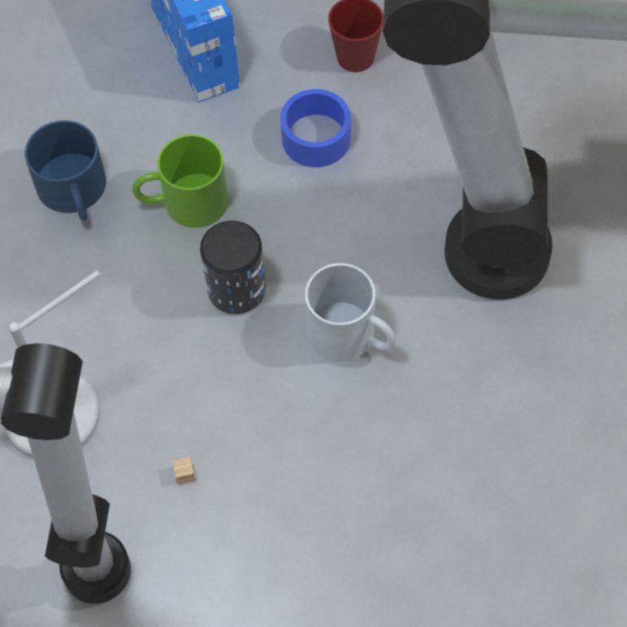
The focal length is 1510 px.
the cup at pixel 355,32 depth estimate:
2 m.
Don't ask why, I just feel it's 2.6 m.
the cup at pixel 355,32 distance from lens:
2 m.
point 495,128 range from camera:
1.6 m.
